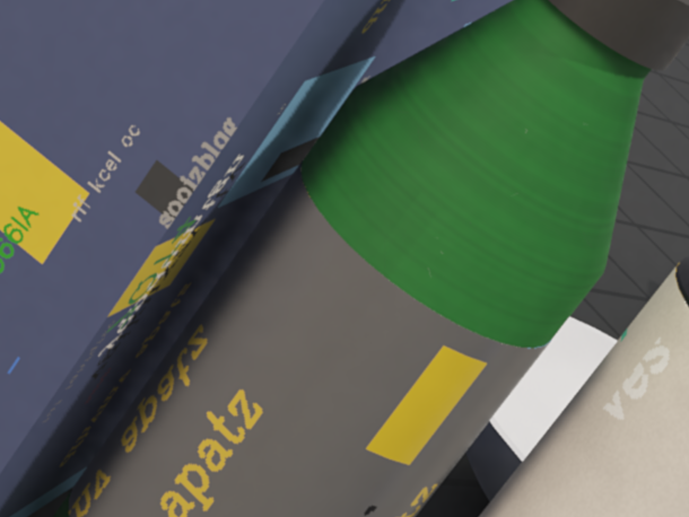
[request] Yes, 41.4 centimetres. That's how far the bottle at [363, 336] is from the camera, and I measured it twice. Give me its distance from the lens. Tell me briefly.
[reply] The bottle at [363, 336] sits 41.4 centimetres from the camera.
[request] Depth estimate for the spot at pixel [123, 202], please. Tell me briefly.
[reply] The spot at pixel [123, 202] sits 40.5 centimetres from the camera.
